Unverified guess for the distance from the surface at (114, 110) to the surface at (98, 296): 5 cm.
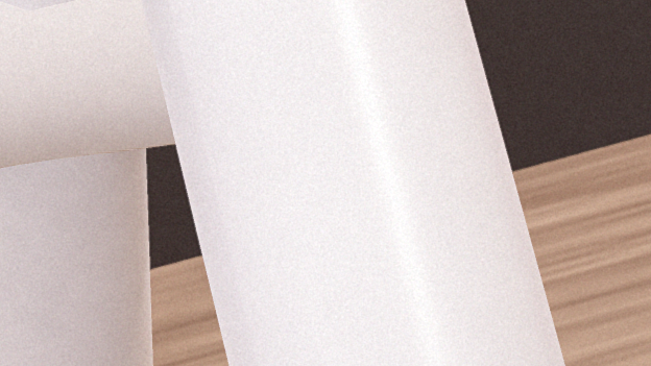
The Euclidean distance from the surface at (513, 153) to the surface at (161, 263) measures 14 cm.
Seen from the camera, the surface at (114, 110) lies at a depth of 80 cm.
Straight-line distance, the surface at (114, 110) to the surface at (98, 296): 6 cm.
